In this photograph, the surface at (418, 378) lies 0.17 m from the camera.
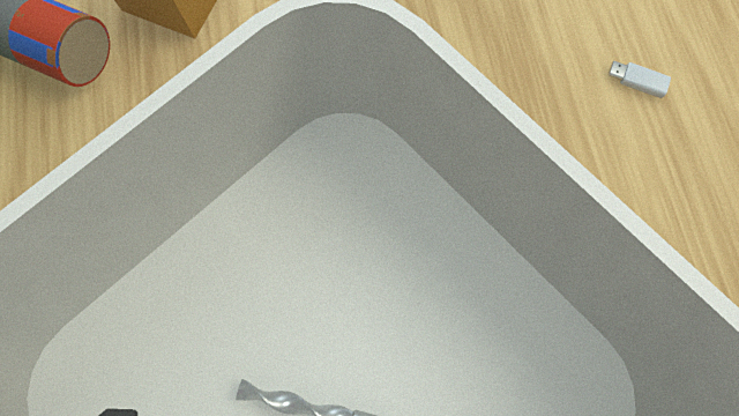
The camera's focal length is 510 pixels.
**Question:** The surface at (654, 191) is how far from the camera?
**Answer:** 0.19 m

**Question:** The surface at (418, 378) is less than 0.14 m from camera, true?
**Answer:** No

